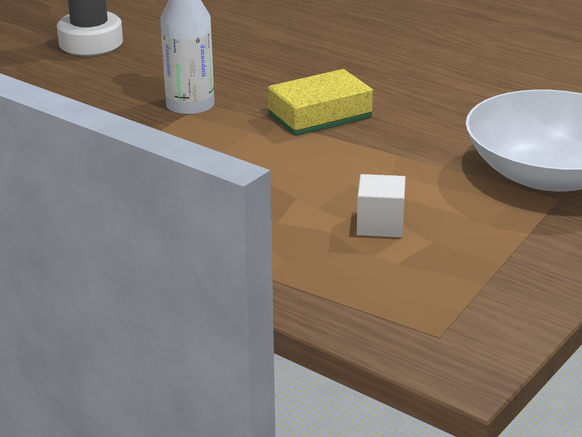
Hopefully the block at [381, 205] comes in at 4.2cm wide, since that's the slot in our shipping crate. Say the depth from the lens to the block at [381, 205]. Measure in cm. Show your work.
Physical span: about 4.5 cm
Edges: (357, 204), (403, 206)
Span in pixels = sqrt((403 - 357)^2 + (206 - 204)^2) = 46 px
Focal length: about 1200 px
Depth = focal length * physical span / span in pixels = 1200 * 4.5 / 46 = 117.4 cm
